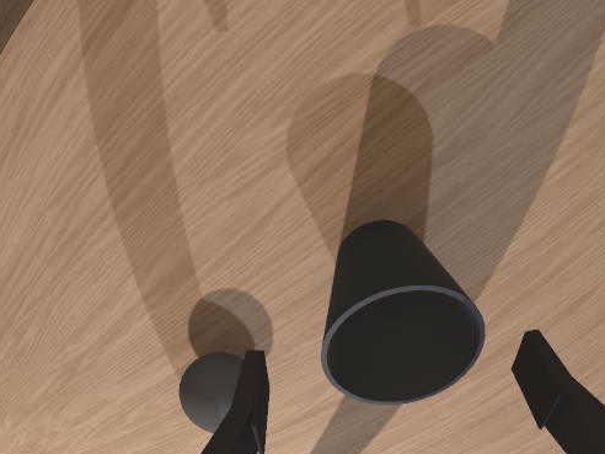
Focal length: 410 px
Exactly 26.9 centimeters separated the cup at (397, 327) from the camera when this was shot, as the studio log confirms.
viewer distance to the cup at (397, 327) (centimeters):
26.9
